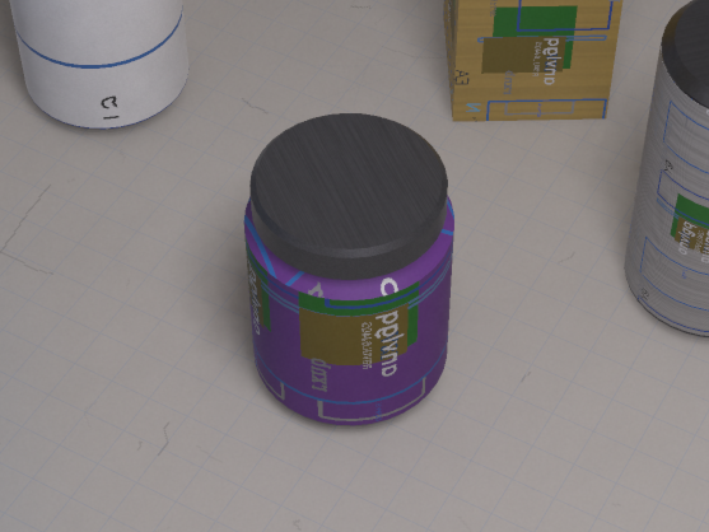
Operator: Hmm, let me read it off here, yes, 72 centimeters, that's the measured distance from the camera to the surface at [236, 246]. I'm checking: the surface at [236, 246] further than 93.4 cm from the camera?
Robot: nope
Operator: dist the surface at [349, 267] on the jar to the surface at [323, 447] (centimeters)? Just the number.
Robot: 9.1
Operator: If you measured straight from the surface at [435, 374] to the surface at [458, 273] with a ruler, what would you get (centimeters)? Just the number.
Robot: 6.1
